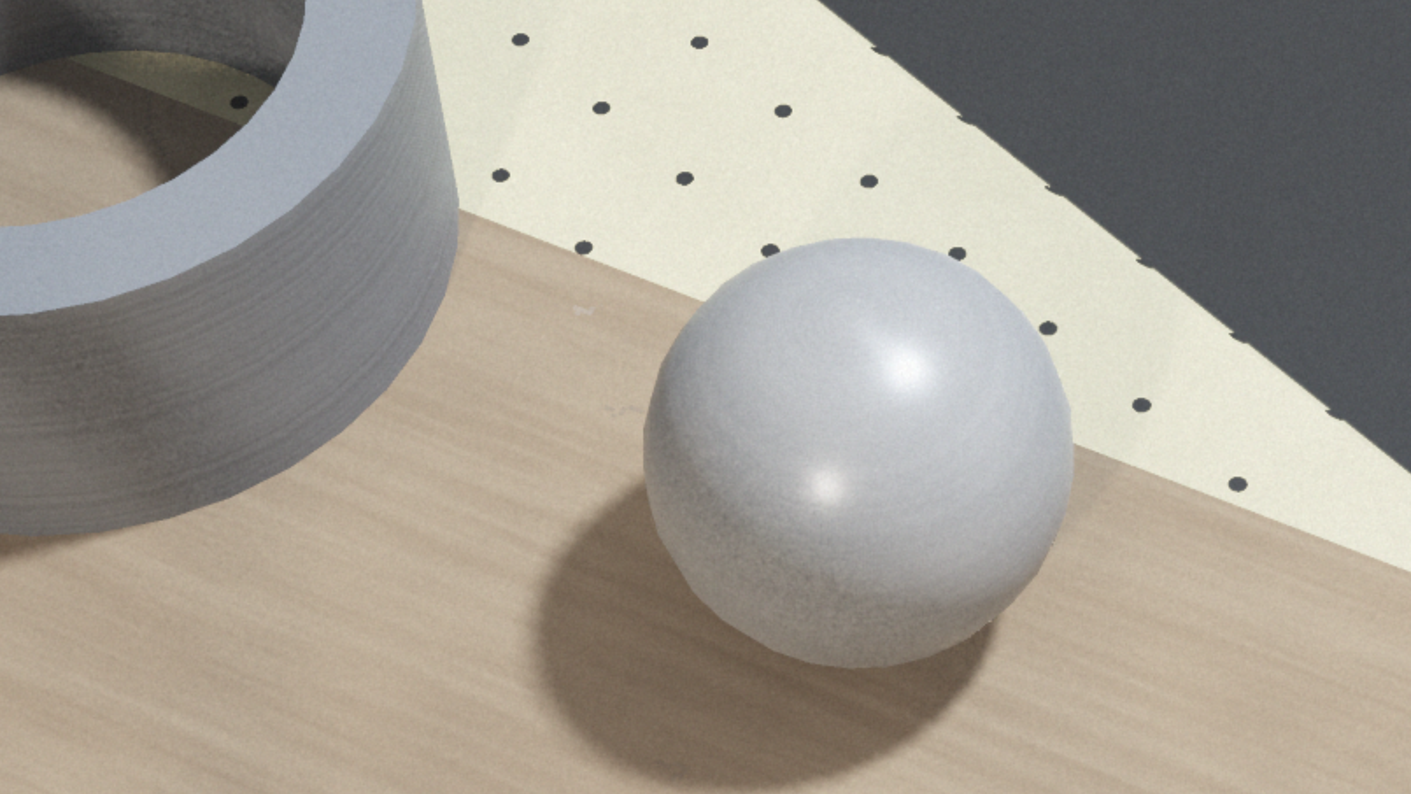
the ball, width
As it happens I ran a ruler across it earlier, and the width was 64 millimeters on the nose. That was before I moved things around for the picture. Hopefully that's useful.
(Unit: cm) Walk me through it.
Physical size ~ 6.4 cm, as given
There's nothing to calculate: the width is 6.4 cm.
